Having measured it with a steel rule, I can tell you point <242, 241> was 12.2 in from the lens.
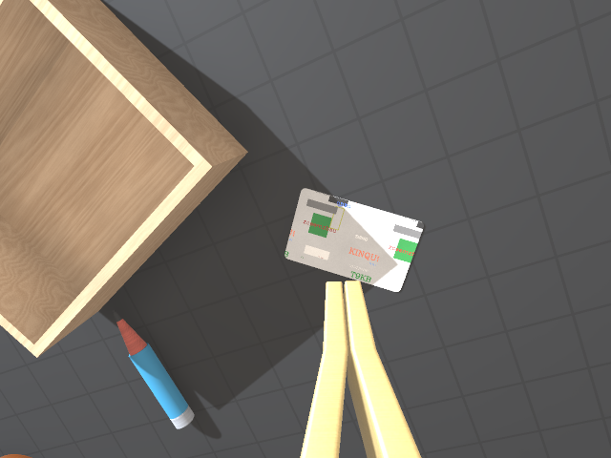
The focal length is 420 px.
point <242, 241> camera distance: 12.2 in
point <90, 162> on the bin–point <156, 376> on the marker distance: 6.8 in
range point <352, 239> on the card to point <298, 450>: 7.6 in
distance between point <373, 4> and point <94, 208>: 9.5 in
